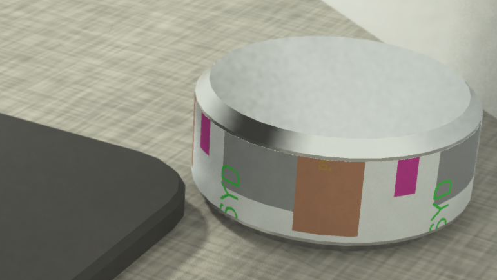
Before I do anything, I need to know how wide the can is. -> Approximately 82 millimetres.
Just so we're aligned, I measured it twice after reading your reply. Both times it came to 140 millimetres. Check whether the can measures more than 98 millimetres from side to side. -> Yes.
